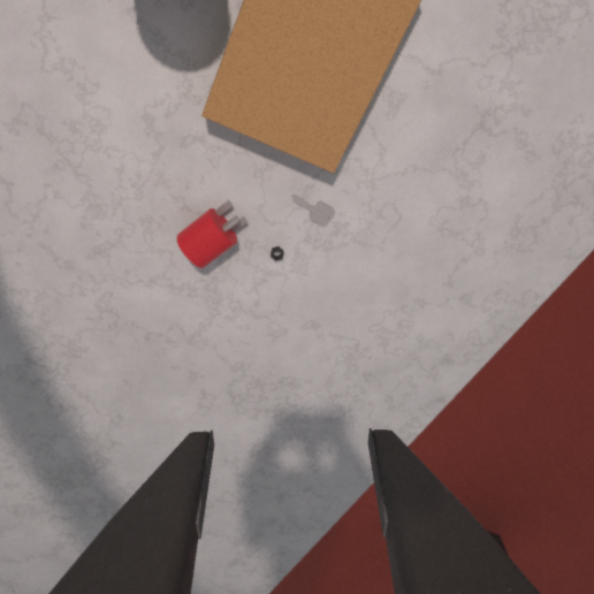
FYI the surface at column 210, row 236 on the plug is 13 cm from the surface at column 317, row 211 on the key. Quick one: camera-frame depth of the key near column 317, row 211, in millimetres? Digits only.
638
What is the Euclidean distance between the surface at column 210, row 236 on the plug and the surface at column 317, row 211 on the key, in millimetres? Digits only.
130
